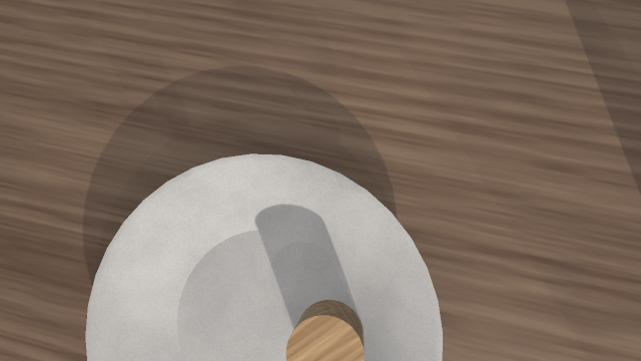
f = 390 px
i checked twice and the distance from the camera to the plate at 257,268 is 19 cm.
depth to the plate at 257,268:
19 cm.
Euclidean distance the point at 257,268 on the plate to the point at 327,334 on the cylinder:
5.1 cm.
